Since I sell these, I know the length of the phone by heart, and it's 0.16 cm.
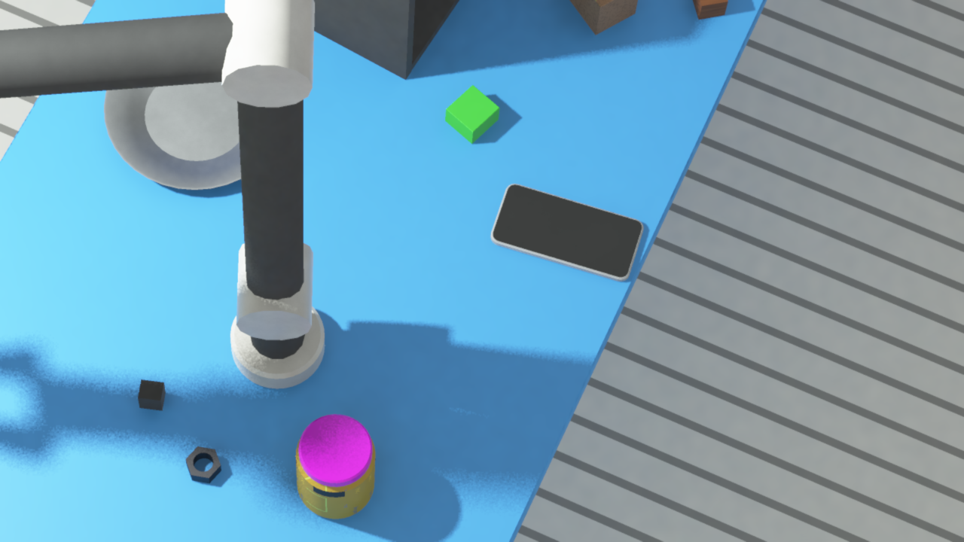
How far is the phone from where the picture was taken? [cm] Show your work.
0.16 cm can't be right, so I'll go by the picture.
Physical size ≈ 15.5 cm
Endpoints: (499, 212), (636, 253)
Apparent size = sqrt((636 - 499)^2 + (253 - 212)^2) = 143 px
Focal length ≈ 2700 px
Depth = focal length * physical size / apparent size = 2700 * 15.5 / 143 = 292.7 cm
